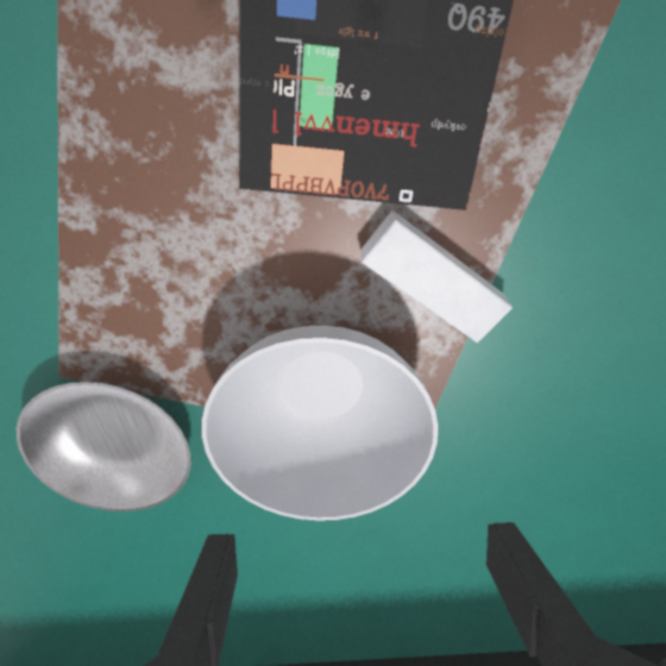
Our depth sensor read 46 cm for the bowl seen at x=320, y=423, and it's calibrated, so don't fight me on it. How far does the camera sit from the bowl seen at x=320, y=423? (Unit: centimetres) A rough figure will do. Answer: 46 cm from the camera.
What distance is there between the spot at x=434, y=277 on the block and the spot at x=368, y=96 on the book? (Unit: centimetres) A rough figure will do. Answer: I get 13 cm.
